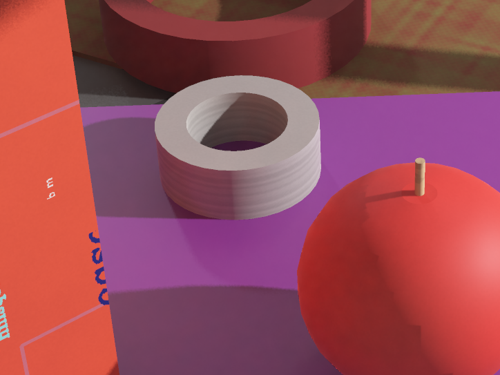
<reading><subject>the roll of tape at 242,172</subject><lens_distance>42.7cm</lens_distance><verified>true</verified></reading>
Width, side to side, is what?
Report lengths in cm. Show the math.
Depth = 42.7 cm (given)
Opposite edges: (157, 150), (319, 144)
Apparent span = √((319 - 157)² + (150 - 144)²) = 162 px
Focal length ≈ 1590 px
Real span = depth · apparent span / focal length = 42.7 · 162 / 1590 = 4.4 cm
